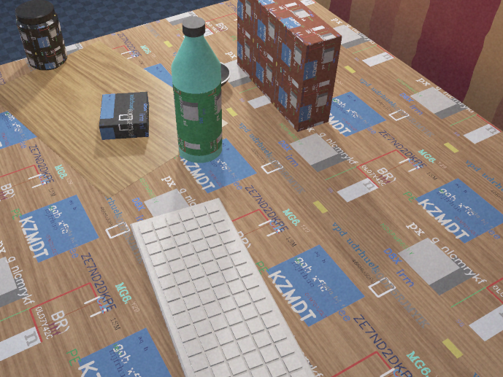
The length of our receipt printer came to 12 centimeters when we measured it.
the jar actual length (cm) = 12.1
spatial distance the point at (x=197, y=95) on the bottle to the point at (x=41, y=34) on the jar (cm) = 38.5
